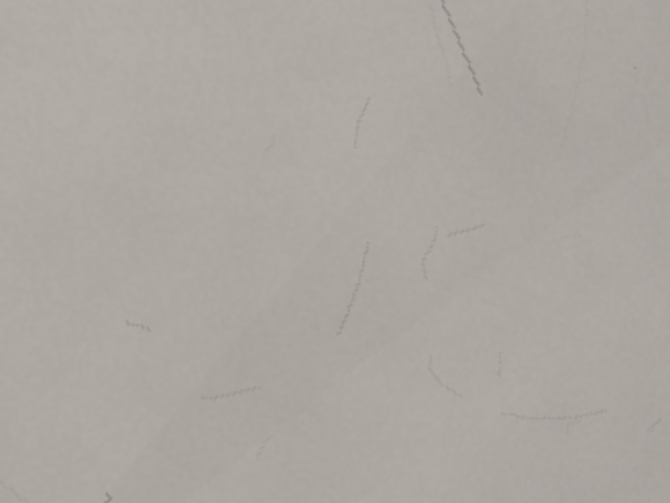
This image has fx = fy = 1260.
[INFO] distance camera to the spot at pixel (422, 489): 15 centimetres
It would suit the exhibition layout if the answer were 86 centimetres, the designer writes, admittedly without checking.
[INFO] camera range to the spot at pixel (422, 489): 15 centimetres
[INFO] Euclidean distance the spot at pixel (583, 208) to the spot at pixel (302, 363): 4 centimetres
